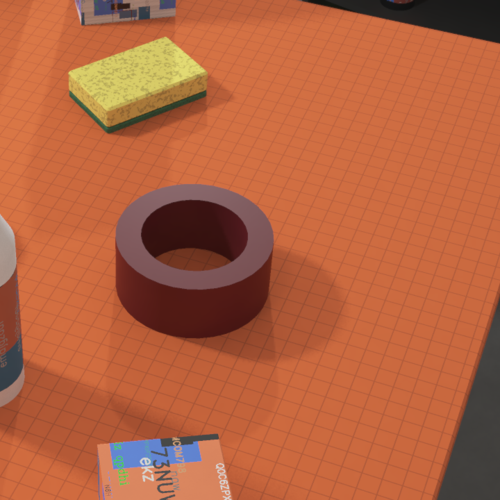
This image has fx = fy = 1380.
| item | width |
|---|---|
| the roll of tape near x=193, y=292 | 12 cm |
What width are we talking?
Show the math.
Actual span = 12.0 cm (your figure)
There's nothing to calculate: the width is 12.0 cm.
